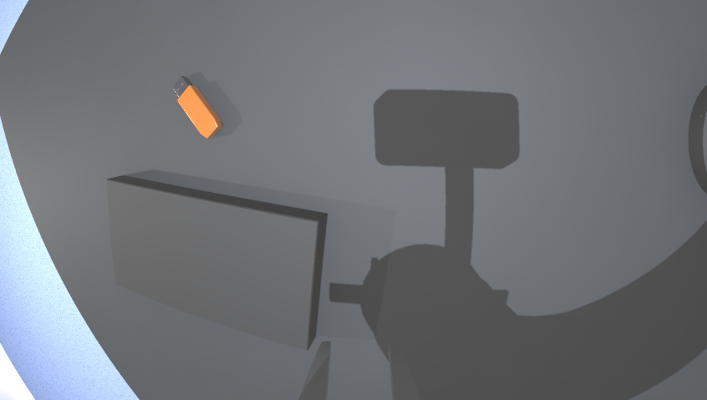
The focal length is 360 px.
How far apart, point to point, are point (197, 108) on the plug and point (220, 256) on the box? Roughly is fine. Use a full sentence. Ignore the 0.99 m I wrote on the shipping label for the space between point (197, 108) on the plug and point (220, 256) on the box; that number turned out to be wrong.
Going straight from point (197, 108) on the plug to point (220, 256) on the box covers 0.1 m.

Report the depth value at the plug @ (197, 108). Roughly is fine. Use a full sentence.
The plug @ (197, 108) is at a depth of 0.23 m.

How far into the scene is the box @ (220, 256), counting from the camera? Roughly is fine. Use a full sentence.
The camera is separated from the box @ (220, 256) by 0.23 m.

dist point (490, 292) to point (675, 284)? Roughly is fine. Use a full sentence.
In the real scene, point (490, 292) and point (675, 284) are separated by 0.16 m, point to point.

